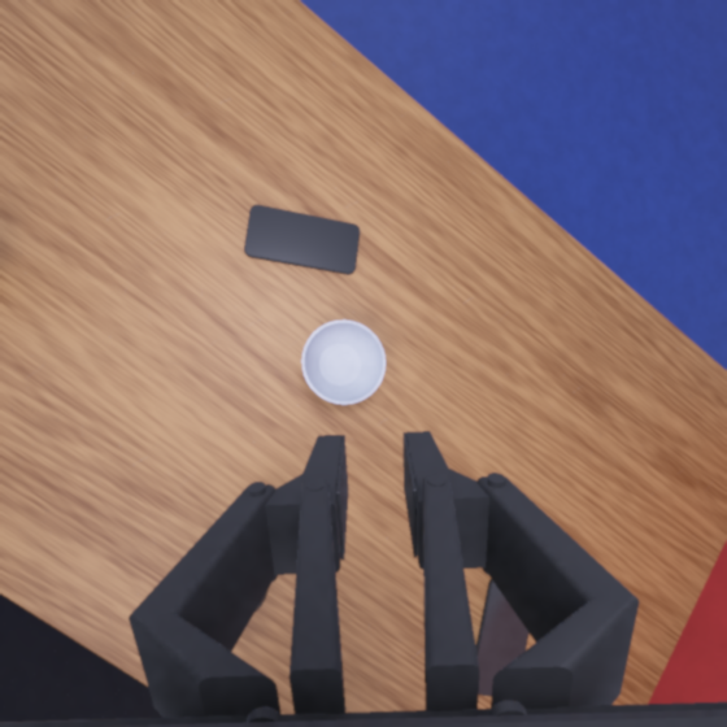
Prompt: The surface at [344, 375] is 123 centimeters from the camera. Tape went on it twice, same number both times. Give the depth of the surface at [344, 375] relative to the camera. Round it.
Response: 123 centimeters

